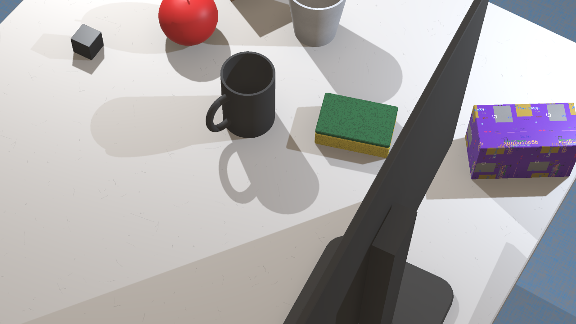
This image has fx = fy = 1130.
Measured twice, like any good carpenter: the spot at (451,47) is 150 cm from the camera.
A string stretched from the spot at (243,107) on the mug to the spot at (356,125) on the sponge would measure 21 cm.
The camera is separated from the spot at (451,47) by 150 cm.
